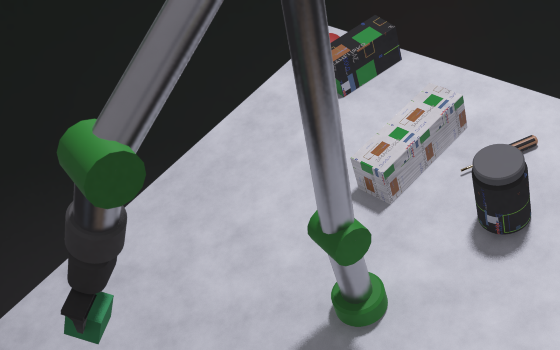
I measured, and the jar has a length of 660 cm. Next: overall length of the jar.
Roughly 12.9 cm. The 660 cm figure must have the wrong number or unit.

